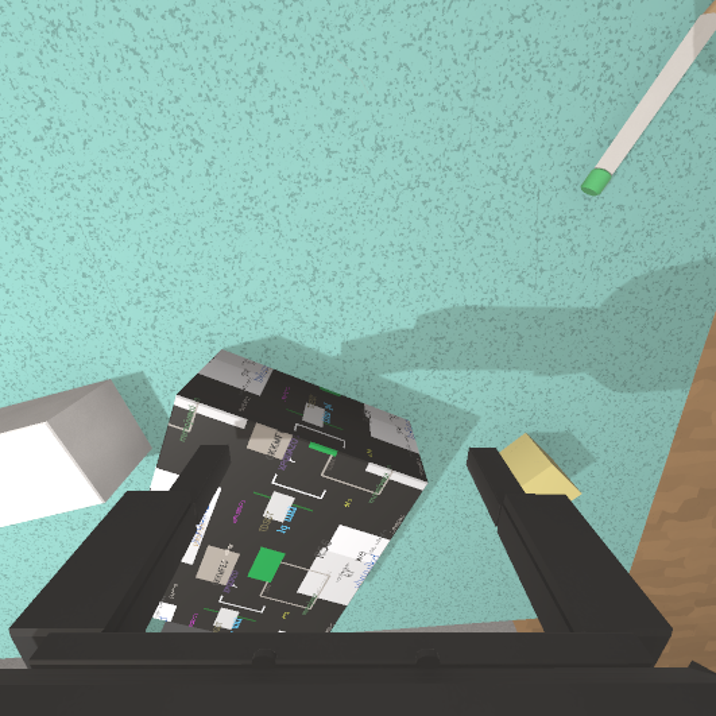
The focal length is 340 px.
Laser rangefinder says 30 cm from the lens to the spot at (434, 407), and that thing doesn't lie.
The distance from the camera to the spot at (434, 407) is 30 cm.
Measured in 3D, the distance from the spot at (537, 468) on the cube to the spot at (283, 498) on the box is 20.4 cm.
